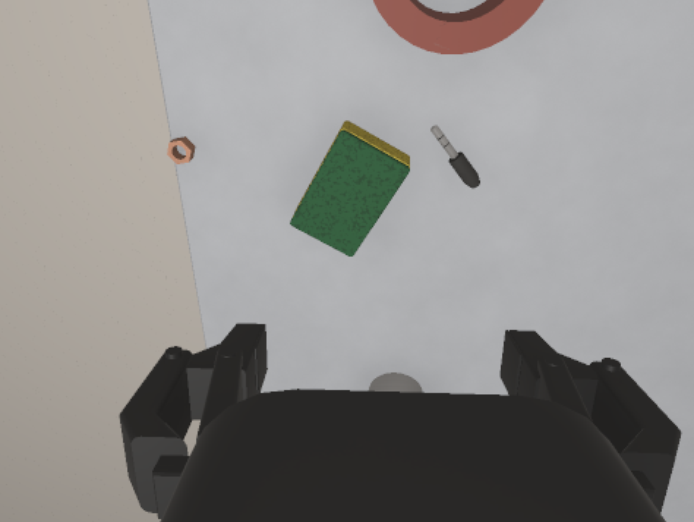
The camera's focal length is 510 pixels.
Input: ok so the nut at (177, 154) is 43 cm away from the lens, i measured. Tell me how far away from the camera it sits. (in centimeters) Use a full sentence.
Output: The distance from the camera to the nut at (177, 154) is 43 cm.
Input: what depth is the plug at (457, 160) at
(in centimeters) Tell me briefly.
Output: The camera depth at the plug at (457, 160) is 40 cm.
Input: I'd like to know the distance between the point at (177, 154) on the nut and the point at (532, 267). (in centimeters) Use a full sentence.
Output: Going straight from the point at (177, 154) on the nut to the point at (532, 267) covers 32 cm.
